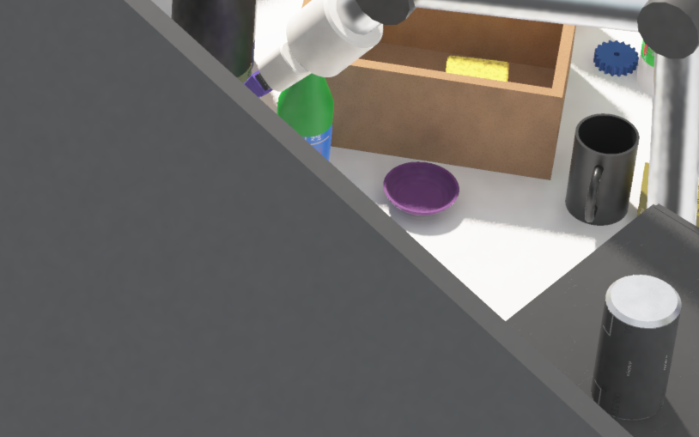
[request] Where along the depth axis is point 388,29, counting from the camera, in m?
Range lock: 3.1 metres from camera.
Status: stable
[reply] That's given as 3.1 metres.
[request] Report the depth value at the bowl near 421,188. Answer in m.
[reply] 2.97 metres.
